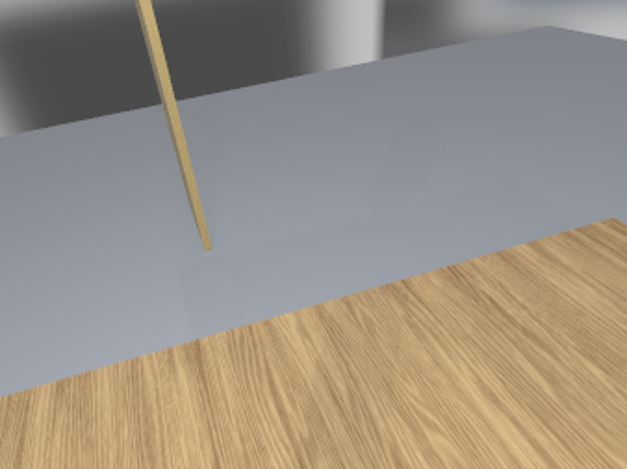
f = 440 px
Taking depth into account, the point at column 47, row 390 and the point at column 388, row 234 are 1.905 meters apart.
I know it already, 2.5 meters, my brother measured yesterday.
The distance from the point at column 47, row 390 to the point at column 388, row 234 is 2.5 meters.
